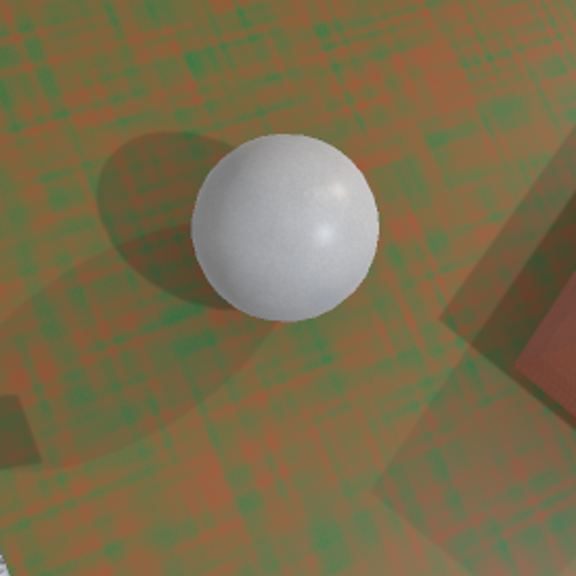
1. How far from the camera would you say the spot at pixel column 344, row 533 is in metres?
0.207 m
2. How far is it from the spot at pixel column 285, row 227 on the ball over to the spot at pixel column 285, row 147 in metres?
0.021 m
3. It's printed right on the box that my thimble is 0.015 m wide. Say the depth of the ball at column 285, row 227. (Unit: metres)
0.177 m
